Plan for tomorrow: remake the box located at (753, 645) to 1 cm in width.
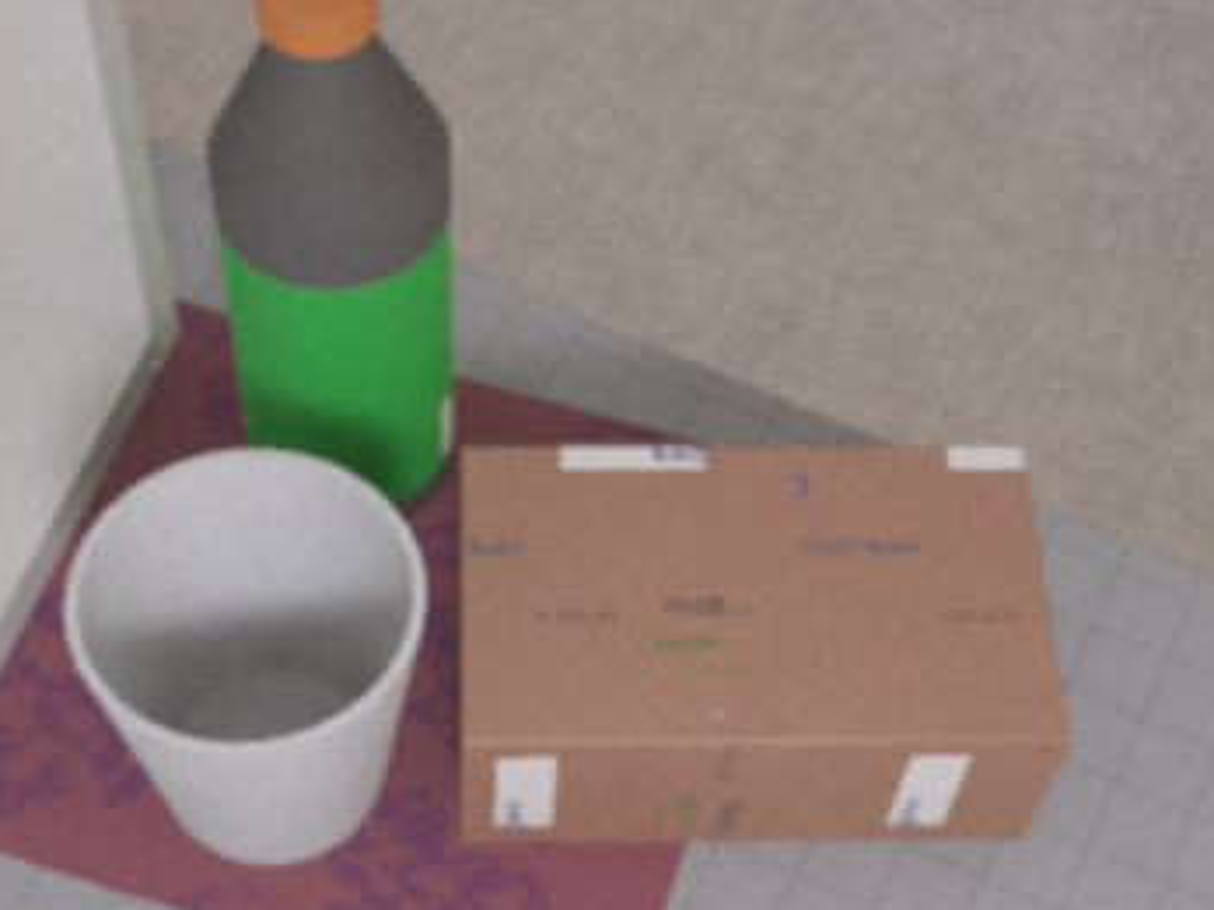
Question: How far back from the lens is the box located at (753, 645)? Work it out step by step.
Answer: Physical size ≈ 10.9 cm
Opposite edges: (766, 449), (766, 838)
Size in the image = 838 − 449 = 389 px
Focal length ≈ 2130 px
Distance = focal length × physical size / size in the image = 2130 × 10.9 / 389 = 59.7 cm
